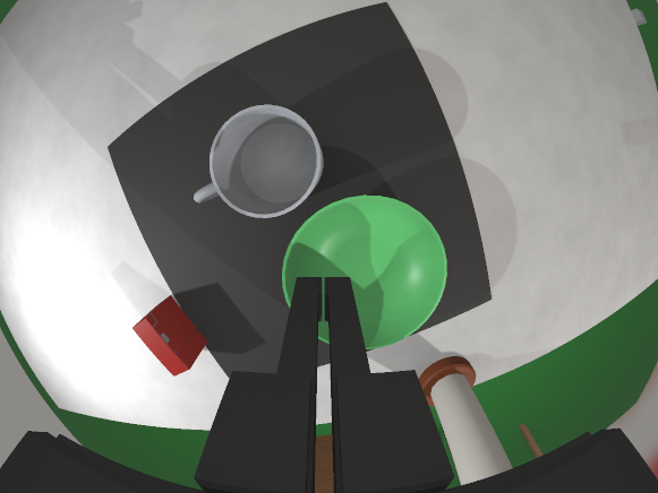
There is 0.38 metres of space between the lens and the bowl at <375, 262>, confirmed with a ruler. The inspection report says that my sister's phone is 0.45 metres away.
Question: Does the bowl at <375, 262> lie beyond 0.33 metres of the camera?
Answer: Yes.

